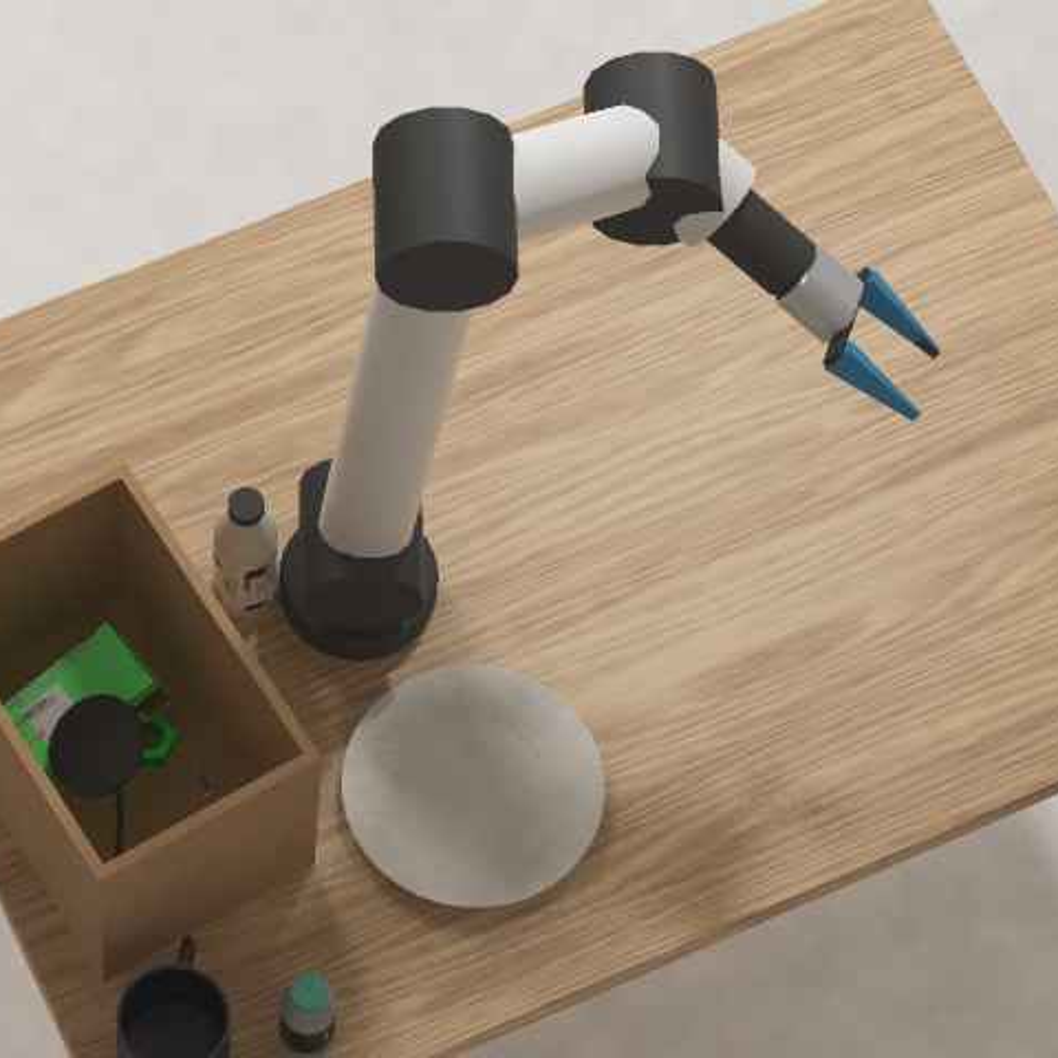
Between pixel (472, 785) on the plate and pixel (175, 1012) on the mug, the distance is 0.32 m.
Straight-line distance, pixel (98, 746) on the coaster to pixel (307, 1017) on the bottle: 0.28 m.
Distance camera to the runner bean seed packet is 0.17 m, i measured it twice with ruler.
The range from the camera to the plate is 3.58 m.
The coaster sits 3.48 m from the camera.
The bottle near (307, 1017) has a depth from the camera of 3.4 m.
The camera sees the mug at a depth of 3.48 m.
